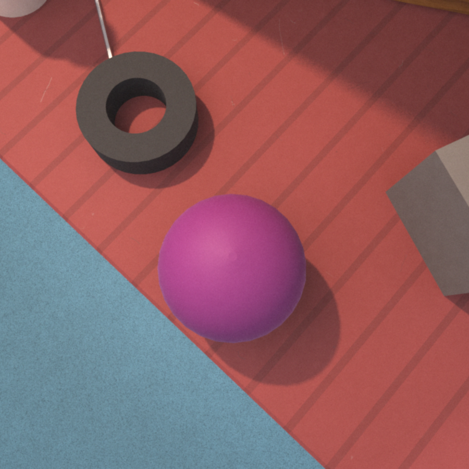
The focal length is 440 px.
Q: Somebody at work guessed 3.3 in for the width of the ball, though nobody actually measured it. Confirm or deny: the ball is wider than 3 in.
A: No.
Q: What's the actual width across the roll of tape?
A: Around 2.5 in.
